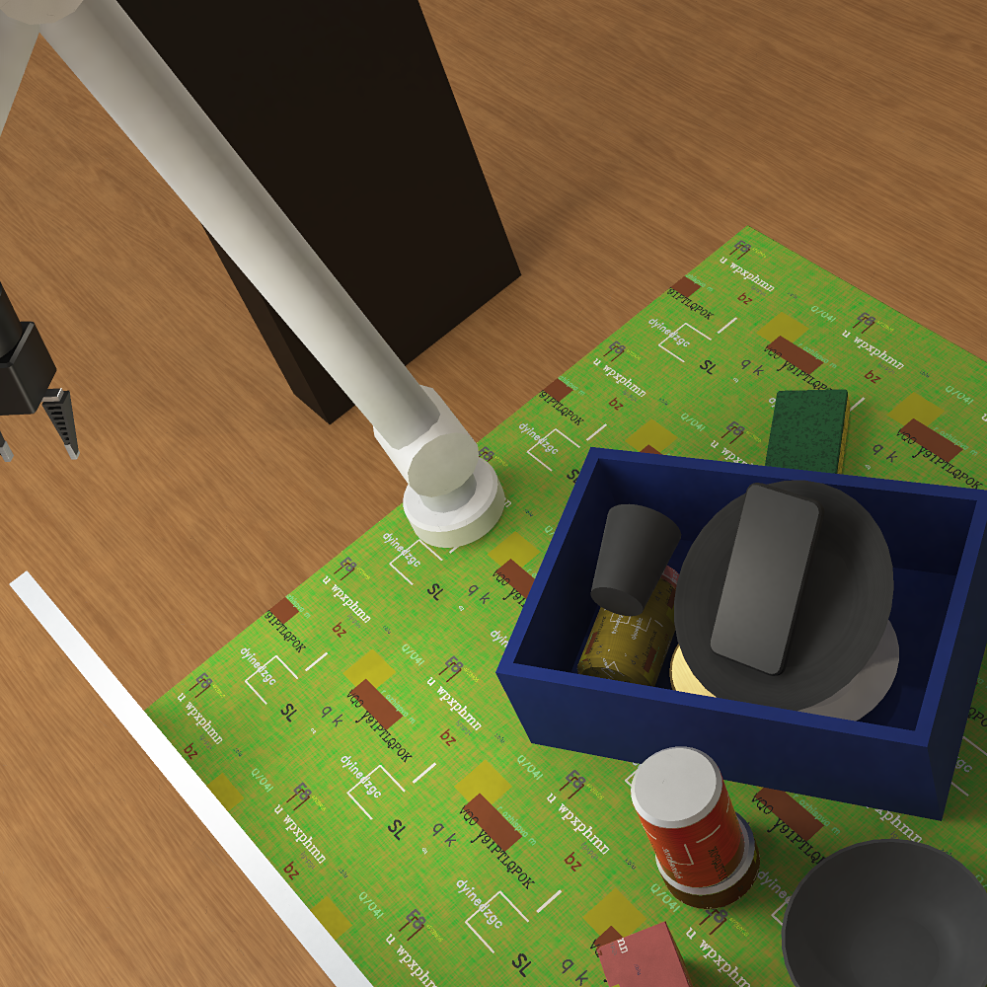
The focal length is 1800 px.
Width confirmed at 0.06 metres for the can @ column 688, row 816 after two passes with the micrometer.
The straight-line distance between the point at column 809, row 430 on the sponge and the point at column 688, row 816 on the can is 0.43 metres.
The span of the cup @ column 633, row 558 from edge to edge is 0.05 metres.
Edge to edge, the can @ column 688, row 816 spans 0.06 metres.
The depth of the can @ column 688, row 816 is 1.18 metres.
